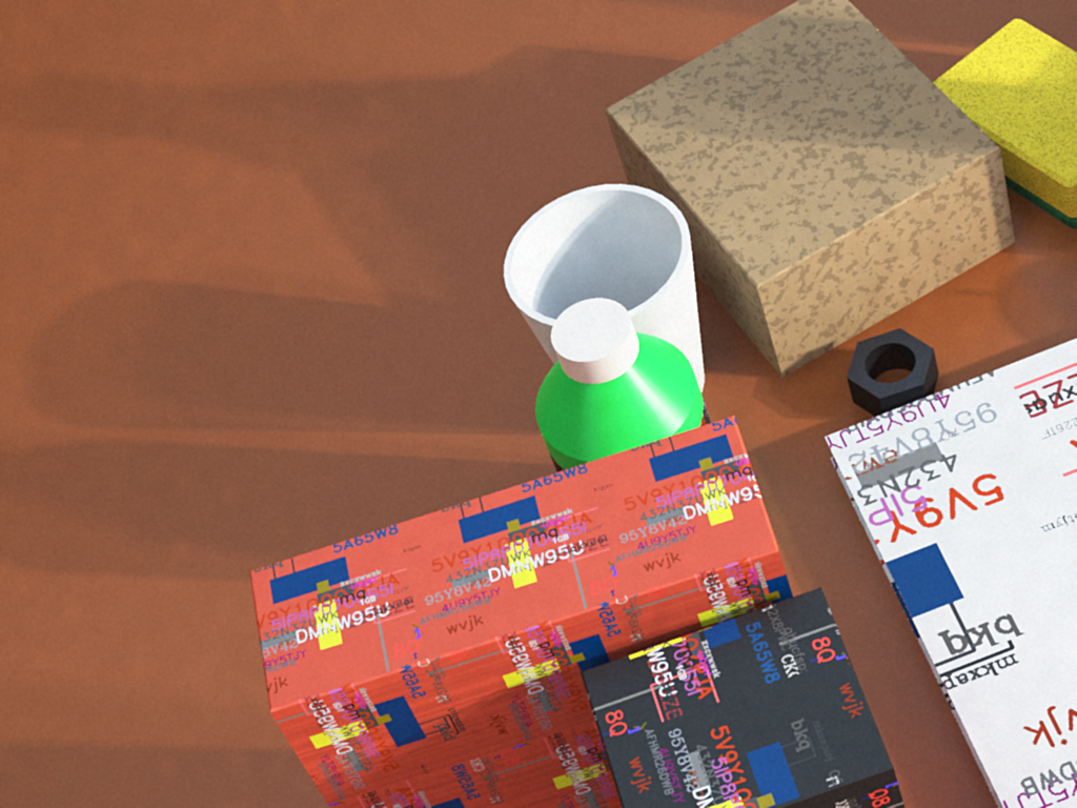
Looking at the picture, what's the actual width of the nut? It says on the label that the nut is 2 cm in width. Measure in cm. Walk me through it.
Real size ≈ 2.0 cm (given)
Answer: 2.0 cm
